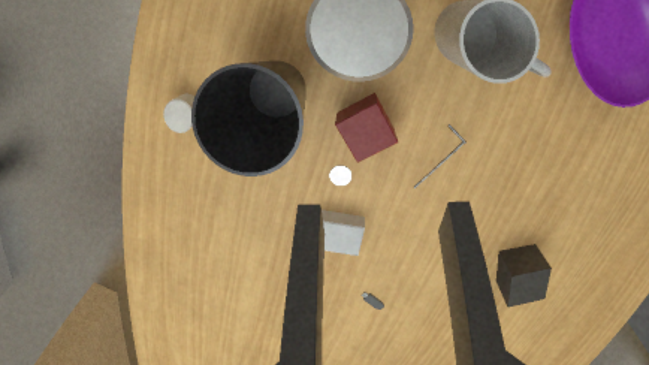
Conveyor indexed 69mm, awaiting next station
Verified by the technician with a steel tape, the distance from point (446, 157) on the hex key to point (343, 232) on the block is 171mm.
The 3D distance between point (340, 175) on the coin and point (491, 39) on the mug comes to 263mm.
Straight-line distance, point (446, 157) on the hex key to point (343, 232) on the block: 171mm.
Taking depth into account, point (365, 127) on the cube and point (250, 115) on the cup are 140mm apart.
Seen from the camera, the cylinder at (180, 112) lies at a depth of 442mm.
